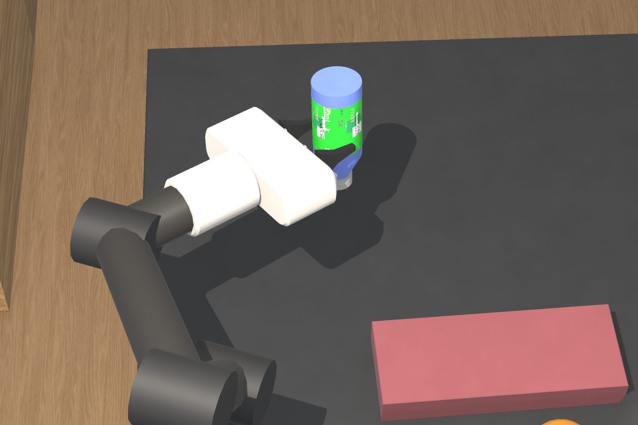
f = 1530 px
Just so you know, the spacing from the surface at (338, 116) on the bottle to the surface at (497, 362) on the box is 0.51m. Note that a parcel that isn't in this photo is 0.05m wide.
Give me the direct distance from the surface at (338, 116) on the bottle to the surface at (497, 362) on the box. 0.51m
